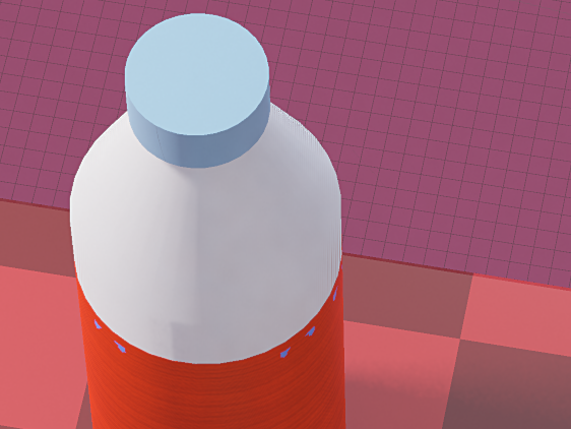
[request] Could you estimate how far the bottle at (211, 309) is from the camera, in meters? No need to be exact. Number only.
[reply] 1.06
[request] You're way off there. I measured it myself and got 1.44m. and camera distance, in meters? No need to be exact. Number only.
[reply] 1.44
